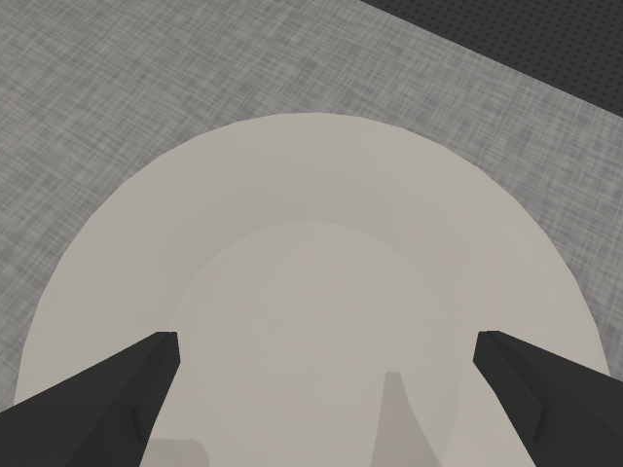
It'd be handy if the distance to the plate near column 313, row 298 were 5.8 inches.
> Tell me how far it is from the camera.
6 inches
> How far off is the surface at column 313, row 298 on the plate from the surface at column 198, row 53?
5.8 inches
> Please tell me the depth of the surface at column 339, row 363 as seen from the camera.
5.7 inches
